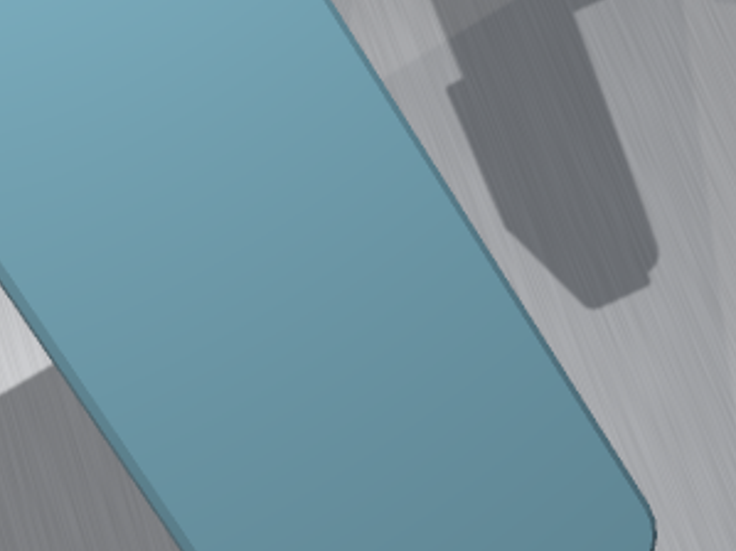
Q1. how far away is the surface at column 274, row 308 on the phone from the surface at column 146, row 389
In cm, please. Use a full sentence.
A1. The 3D distance between the surface at column 274, row 308 on the phone and the surface at column 146, row 389 comes to 2.6 centimeters.

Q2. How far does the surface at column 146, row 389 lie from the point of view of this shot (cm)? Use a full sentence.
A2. The depth of the surface at column 146, row 389 is 58 centimeters.

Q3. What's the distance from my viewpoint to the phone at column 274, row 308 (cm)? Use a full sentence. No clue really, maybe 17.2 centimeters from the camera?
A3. Relative to the camera, the phone at column 274, row 308 sits at a depth of 58.6 centimeters.

